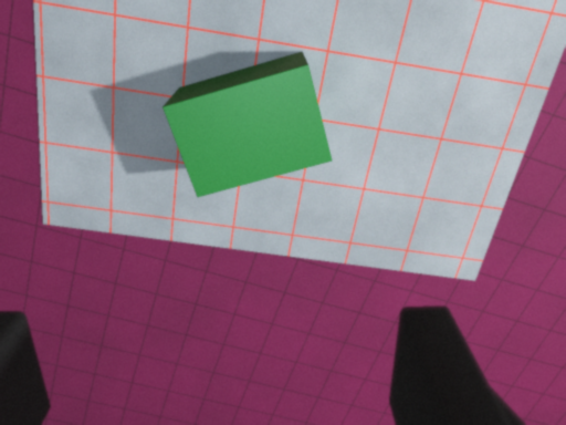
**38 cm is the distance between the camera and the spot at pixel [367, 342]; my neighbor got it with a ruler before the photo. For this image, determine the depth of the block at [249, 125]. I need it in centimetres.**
That's 25 cm.

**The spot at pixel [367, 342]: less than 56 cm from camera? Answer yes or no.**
Yes.

